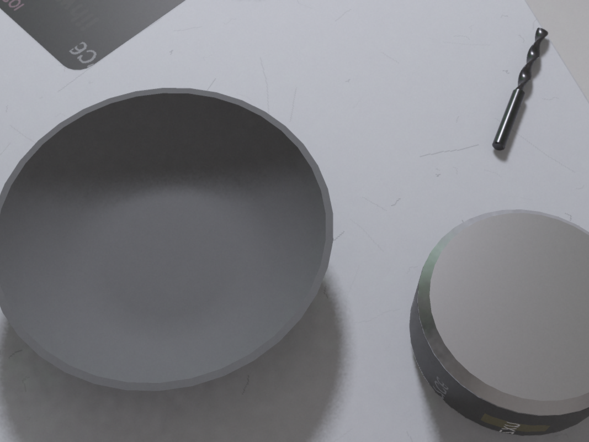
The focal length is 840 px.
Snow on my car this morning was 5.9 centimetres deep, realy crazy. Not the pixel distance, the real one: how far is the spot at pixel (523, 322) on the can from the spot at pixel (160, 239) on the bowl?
15.6 centimetres
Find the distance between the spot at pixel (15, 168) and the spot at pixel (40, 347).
8.3 centimetres
